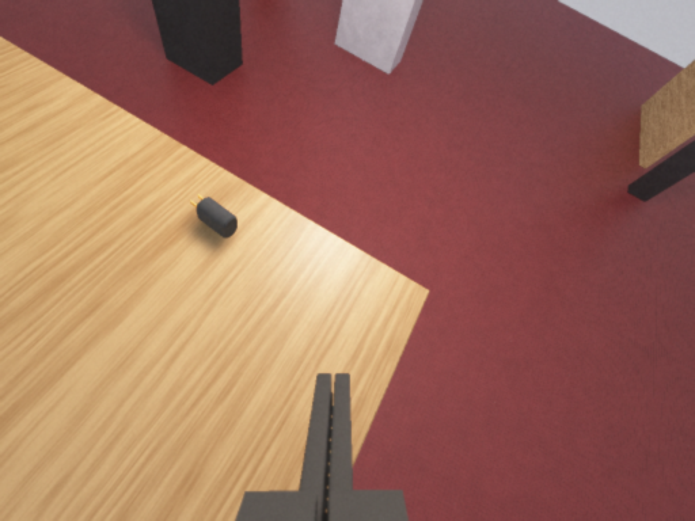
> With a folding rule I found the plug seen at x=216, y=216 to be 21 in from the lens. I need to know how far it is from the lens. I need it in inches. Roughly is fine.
21 in
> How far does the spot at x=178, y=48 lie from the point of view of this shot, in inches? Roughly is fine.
about 80 in
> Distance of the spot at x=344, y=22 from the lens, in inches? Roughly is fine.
about 98 in
